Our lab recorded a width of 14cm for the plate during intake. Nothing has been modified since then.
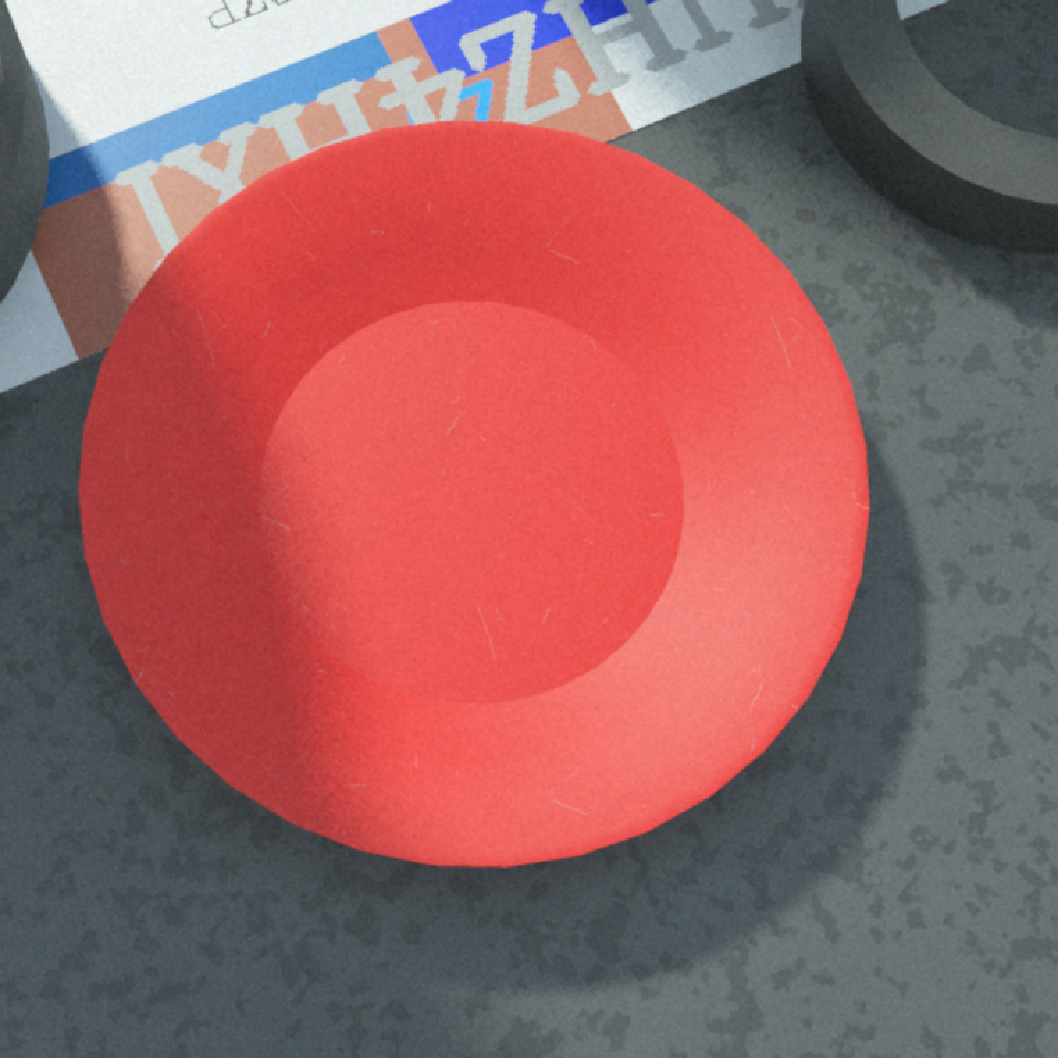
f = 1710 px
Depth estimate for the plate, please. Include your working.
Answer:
Actual size = 14.0 cm (given)
Opposite edges: (79, 492), (866, 492)
Size in pixels = 866 - 79 = 787 px
Distance = focal length × actual size / size in pixels = 1710 × 14.0 / 787 = 30.4 cm
